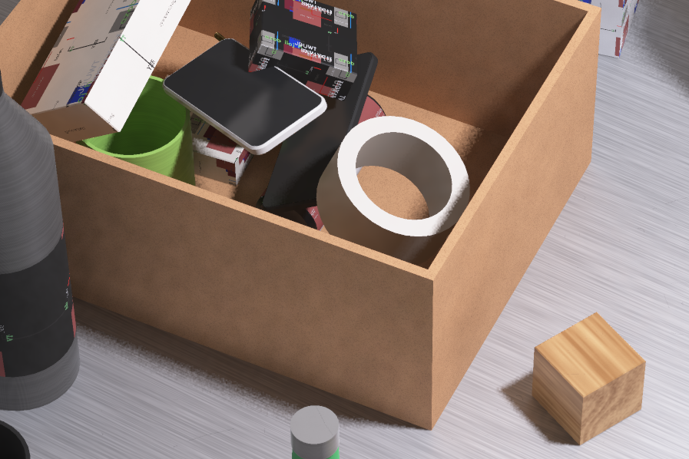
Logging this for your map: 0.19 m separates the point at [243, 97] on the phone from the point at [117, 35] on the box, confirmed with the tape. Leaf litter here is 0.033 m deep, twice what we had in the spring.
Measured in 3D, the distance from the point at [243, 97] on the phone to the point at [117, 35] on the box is 0.19 m.
